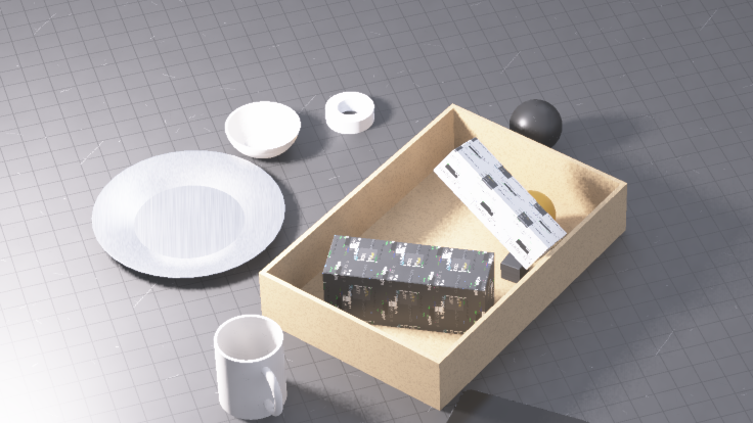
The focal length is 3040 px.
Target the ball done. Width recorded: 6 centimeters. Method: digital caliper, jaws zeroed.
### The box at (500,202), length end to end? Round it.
15 centimeters.

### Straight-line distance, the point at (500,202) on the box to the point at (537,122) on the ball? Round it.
22 centimeters

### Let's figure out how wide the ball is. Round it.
6 centimeters, as you mentioned.

